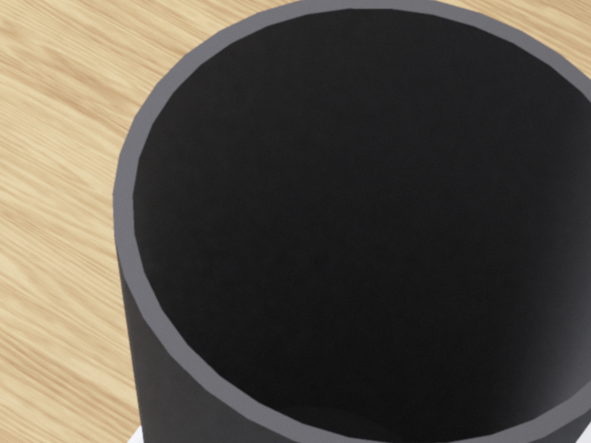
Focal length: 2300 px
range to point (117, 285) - 134.3 centimetres
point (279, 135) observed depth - 38.2 centimetres
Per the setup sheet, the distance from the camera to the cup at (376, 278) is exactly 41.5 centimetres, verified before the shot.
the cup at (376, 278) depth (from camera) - 41.5 centimetres
